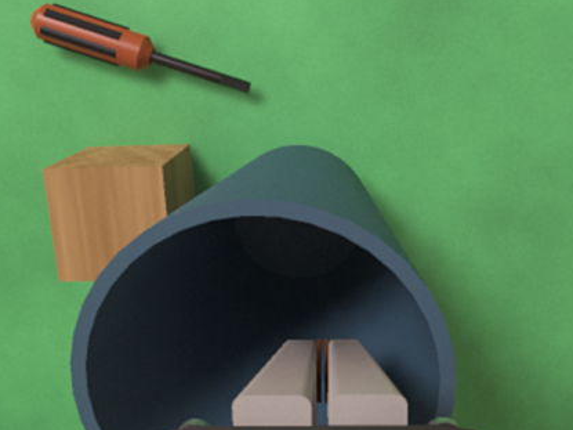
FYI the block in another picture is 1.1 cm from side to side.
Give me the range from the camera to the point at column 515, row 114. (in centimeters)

21.1 cm

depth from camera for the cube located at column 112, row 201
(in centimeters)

19.4 cm

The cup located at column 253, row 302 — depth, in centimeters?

20.9 cm

